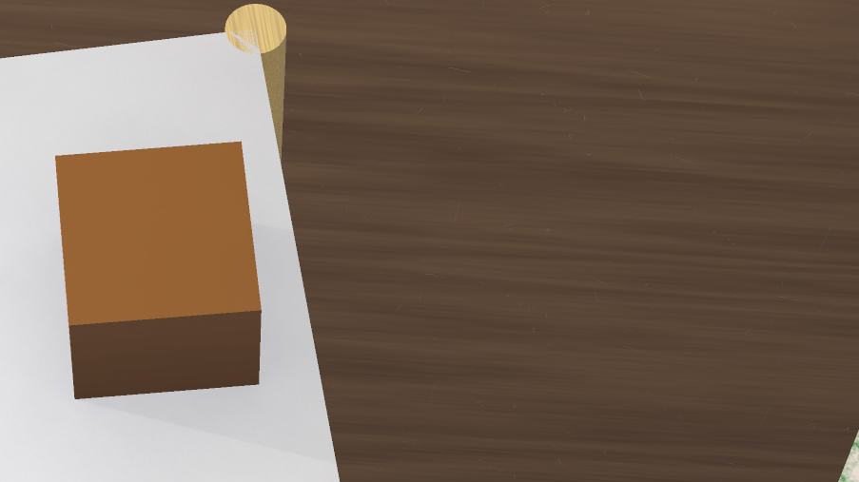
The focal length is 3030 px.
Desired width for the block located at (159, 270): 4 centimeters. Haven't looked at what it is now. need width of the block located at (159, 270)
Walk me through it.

Distance from the camera: about 76.7 cm
Edges: (65, 277), (255, 262)
Size in the image = sqrt((255 - 65)^2 + (277 - 262)^2) = 191 px
True size = distance from the camera * size in the image / focal length = 76.7 * 191 / 3030 = 4.8 cm
